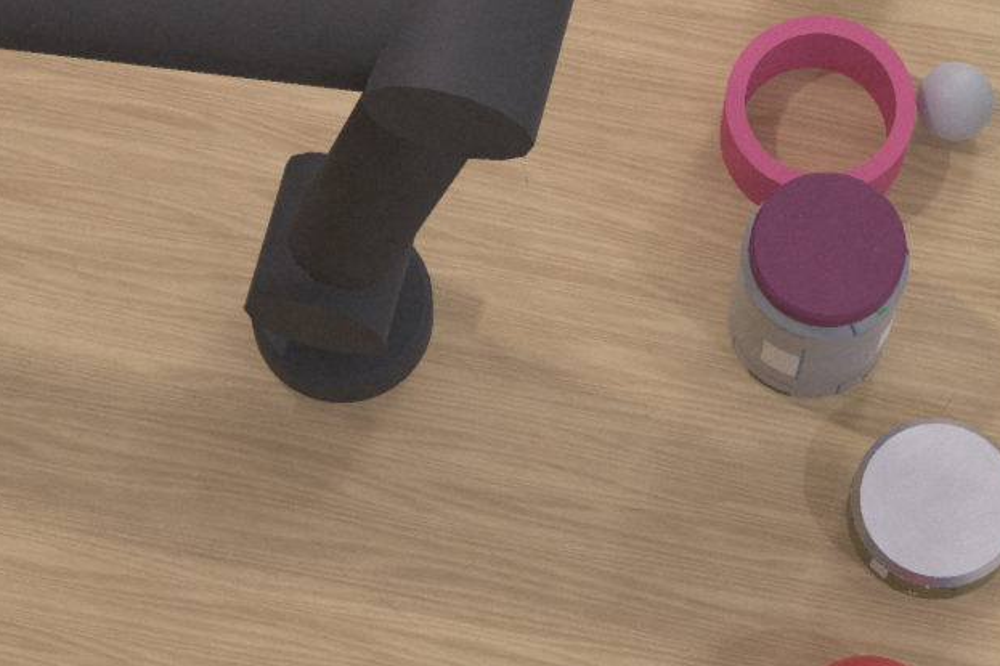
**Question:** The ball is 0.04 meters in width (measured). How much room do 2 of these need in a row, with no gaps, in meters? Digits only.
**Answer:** 0.08

